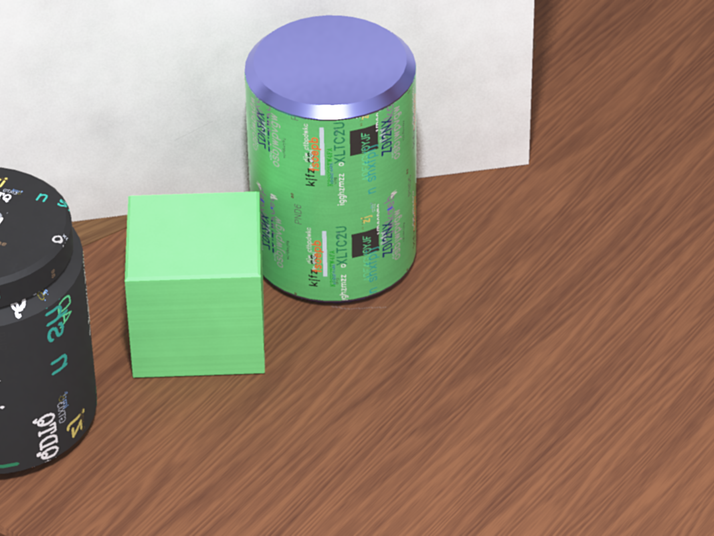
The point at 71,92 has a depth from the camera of 1278mm.
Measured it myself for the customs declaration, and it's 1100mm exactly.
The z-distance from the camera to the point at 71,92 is 1100mm.
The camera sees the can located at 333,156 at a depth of 1051mm.
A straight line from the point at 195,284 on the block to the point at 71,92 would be 107mm long.
